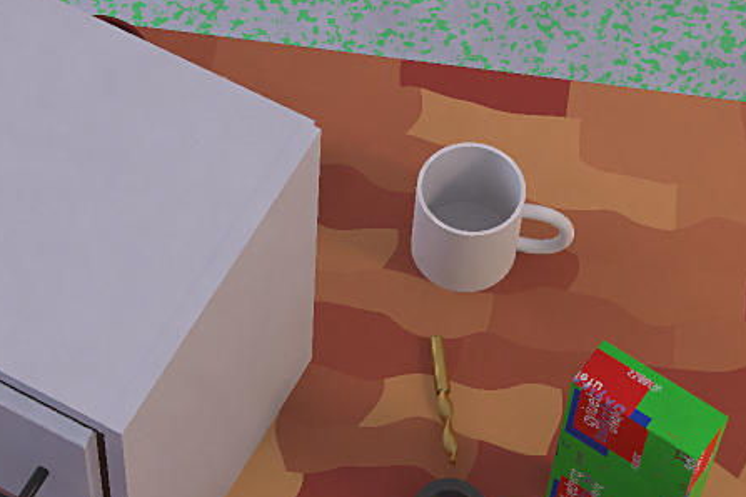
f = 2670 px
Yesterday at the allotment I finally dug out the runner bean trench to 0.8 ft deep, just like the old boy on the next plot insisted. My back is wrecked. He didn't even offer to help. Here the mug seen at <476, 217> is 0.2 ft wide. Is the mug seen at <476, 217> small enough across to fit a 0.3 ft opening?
yep
